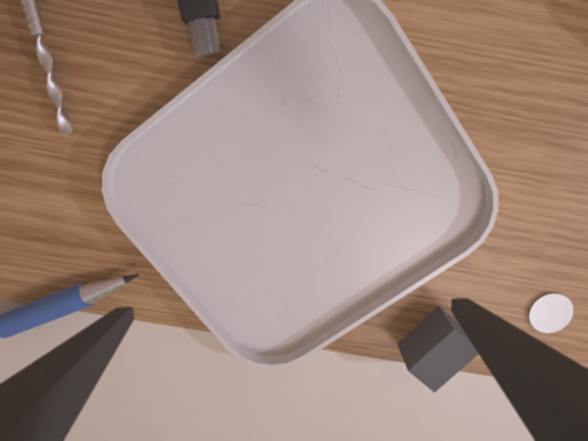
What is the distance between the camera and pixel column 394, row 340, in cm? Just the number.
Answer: 25.7
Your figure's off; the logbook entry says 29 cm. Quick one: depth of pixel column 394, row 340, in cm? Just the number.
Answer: 29
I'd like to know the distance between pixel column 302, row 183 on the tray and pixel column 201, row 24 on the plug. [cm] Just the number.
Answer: 10
